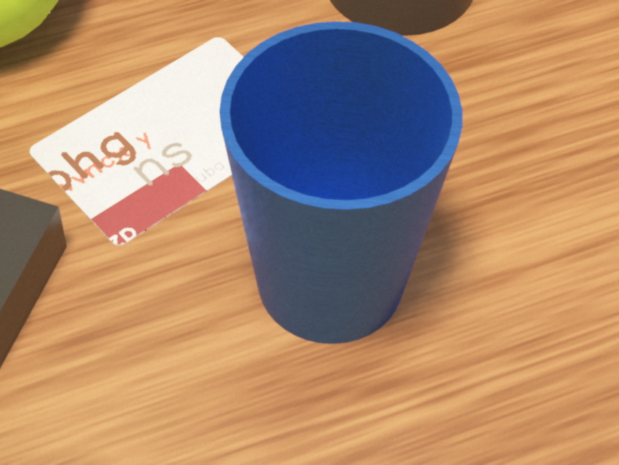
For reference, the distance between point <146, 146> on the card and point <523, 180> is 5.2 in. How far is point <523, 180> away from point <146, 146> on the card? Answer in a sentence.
The direct distance between point <146, 146> on the card and point <523, 180> works out to 5.2 in.
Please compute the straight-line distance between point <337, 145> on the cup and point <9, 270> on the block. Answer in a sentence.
Measured point to point, point <337, 145> on the cup and point <9, 270> on the block are 4.3 in apart.
